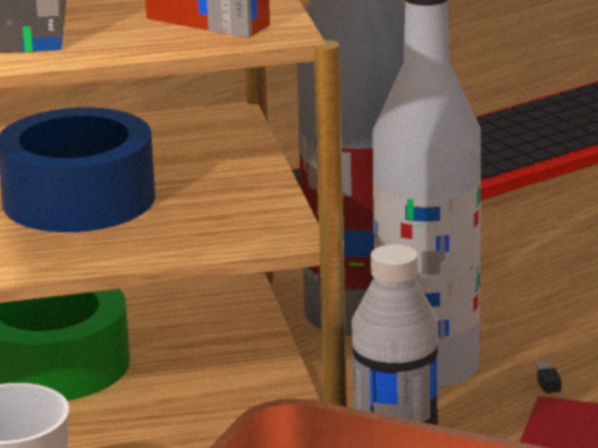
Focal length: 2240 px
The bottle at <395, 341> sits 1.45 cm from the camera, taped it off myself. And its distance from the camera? It looks closer to 1.45 m, so I'd double-check that 1.45 cm.
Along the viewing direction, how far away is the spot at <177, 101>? Approx. 2.14 m.
